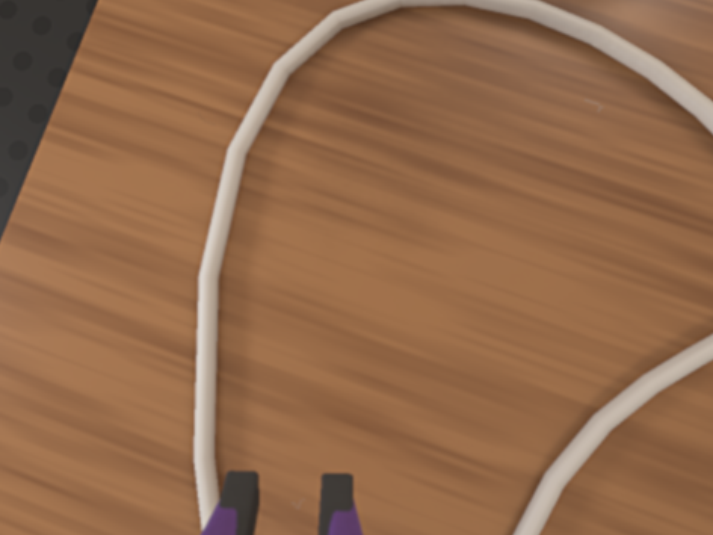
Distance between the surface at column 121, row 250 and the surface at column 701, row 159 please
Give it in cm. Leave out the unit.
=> 18.5
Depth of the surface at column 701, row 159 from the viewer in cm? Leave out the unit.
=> 17.4
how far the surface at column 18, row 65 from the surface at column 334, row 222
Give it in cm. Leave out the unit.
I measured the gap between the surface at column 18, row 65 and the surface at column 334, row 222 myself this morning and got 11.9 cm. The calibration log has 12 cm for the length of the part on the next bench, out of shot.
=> 11.9
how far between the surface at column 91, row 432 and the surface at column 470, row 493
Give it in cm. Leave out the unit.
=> 11.7
